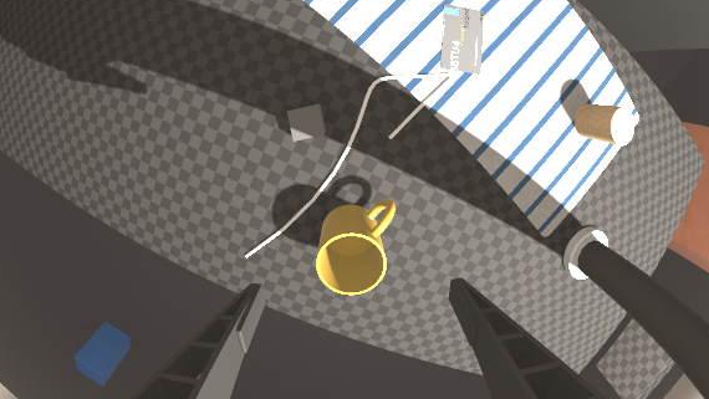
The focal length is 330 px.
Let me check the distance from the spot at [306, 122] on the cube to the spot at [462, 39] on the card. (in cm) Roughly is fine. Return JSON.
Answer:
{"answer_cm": 22}
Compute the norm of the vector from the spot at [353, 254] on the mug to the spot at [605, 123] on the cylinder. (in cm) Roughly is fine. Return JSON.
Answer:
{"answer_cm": 38}
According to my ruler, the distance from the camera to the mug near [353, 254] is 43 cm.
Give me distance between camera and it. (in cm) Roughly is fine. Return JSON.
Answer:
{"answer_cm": 43}
